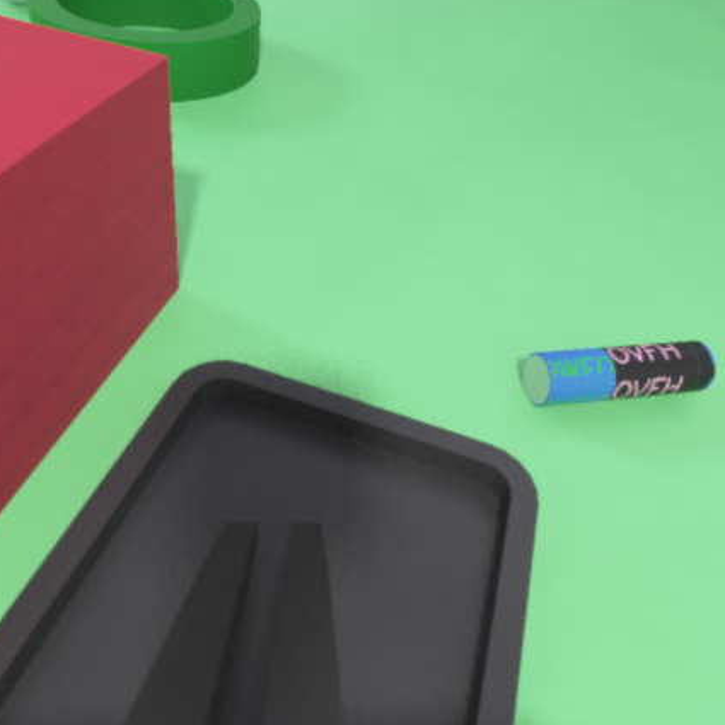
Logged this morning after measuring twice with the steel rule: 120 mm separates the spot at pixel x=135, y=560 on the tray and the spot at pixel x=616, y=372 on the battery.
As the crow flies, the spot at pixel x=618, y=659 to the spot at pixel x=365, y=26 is 340 mm.
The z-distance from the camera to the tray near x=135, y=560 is 122 mm.
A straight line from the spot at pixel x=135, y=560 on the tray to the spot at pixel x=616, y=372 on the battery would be 120 mm long.
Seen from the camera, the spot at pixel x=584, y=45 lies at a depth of 392 mm.
